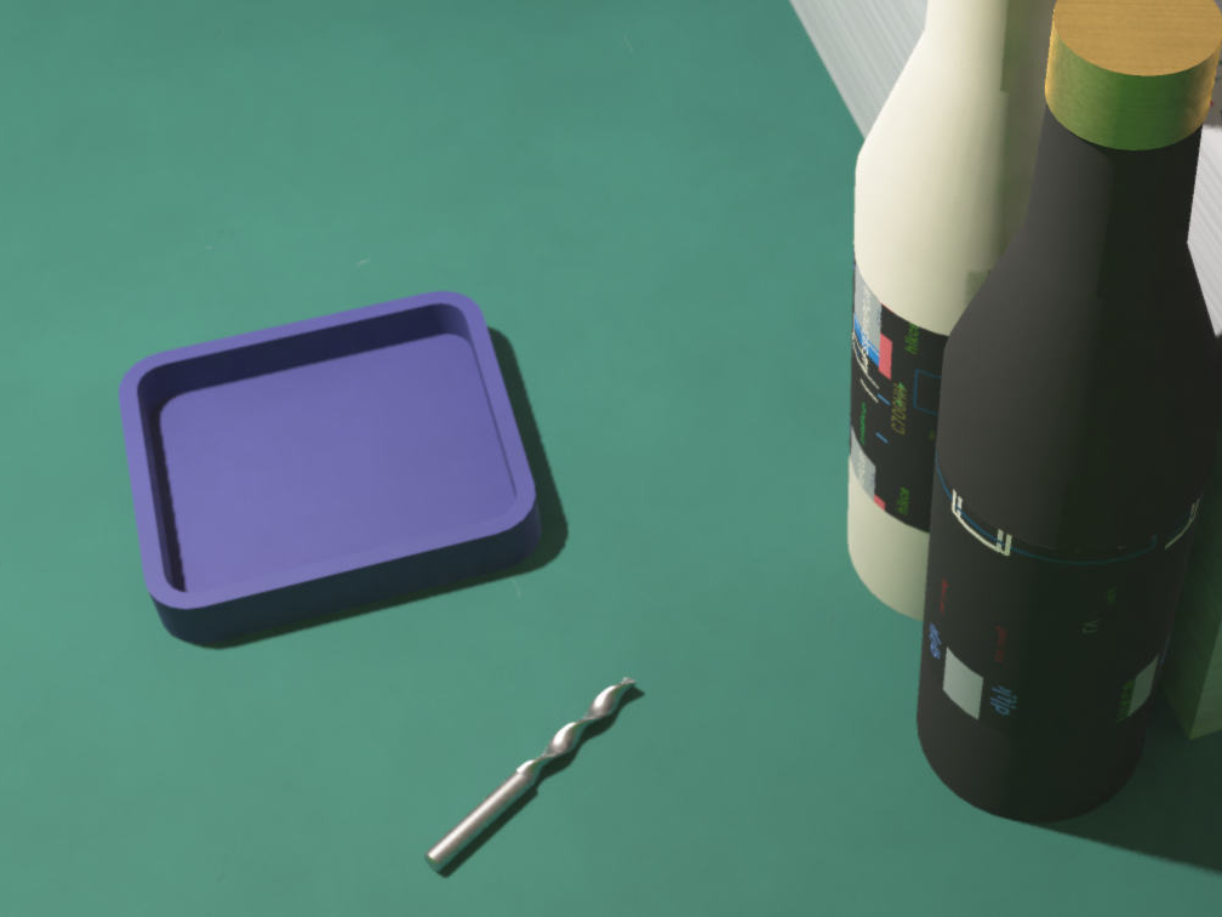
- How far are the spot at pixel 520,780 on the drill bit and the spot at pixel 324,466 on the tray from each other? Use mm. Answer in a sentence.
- That's roughly 124 mm.
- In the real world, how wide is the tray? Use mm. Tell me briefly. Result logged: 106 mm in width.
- 106 mm
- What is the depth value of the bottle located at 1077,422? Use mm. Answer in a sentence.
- The depth is 406 mm.
